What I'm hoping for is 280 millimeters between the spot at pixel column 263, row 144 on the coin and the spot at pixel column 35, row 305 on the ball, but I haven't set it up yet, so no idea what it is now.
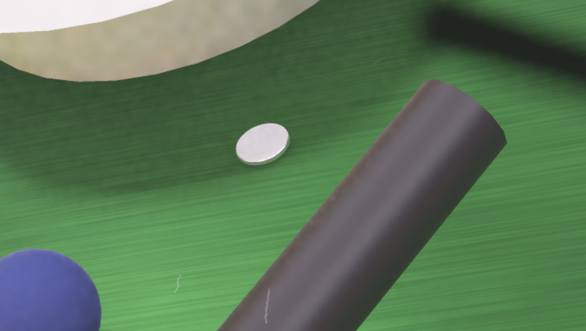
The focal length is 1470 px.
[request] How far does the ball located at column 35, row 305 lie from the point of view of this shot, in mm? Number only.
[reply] 429
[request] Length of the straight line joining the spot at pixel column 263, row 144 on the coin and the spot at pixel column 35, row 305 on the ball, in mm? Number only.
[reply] 109
